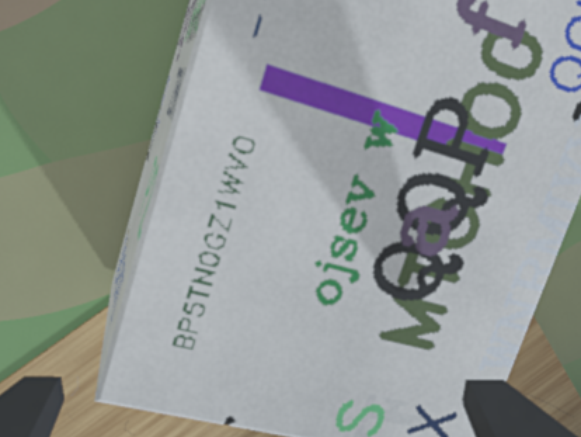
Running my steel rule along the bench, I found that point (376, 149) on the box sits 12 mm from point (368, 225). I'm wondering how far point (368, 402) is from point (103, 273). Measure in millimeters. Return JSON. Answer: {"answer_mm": 77}
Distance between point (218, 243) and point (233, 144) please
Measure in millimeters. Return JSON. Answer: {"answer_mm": 15}
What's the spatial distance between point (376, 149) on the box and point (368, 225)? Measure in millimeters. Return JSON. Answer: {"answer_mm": 12}
